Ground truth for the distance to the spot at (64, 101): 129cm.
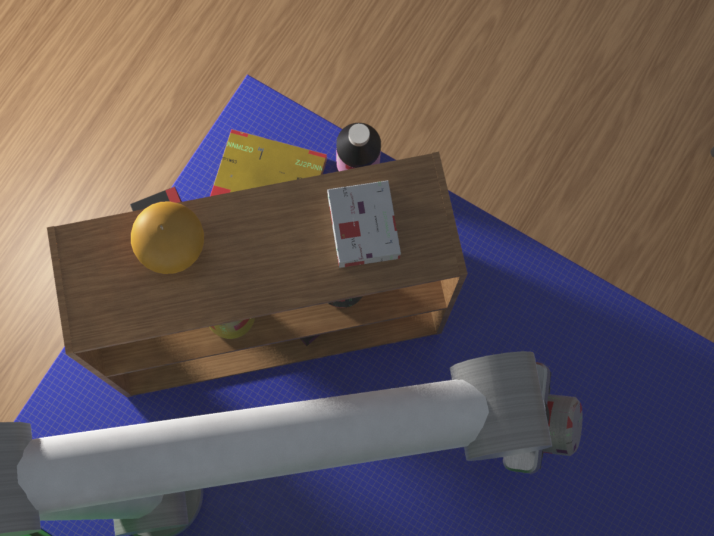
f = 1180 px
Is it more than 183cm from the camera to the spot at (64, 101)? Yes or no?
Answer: No.
